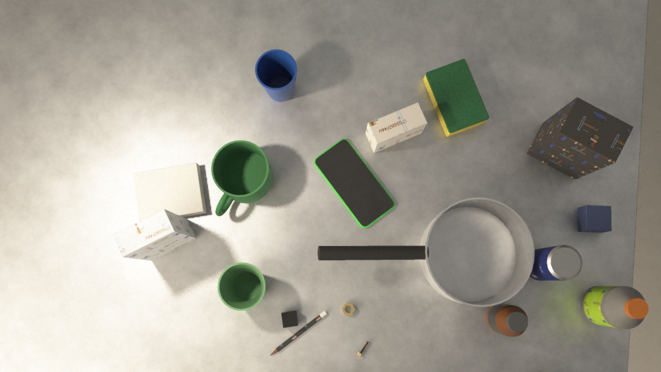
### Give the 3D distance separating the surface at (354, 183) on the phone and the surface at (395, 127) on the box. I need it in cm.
12.7 cm

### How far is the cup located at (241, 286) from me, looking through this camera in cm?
117.9 cm

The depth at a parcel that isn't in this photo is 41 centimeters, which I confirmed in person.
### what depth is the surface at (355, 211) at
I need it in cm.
119.2 cm

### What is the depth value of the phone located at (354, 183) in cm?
119.9 cm

